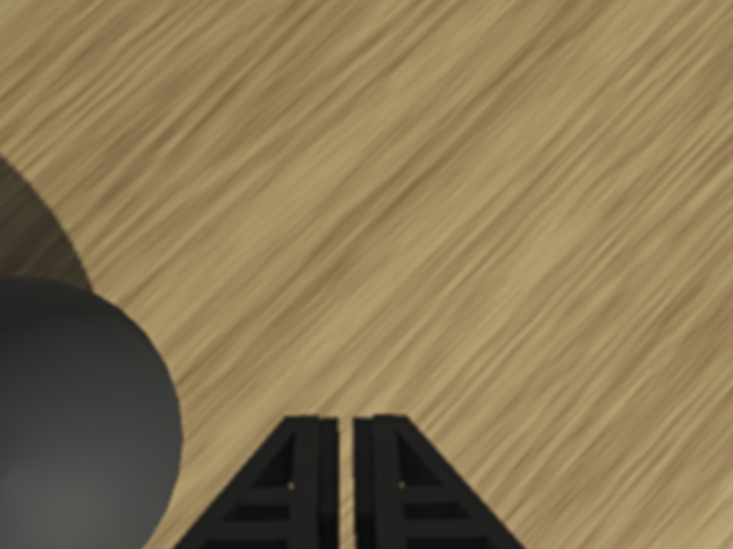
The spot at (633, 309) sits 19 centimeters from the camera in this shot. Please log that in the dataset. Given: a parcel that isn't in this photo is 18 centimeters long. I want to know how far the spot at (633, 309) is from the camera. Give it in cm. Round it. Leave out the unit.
19

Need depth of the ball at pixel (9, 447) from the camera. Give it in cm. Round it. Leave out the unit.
13

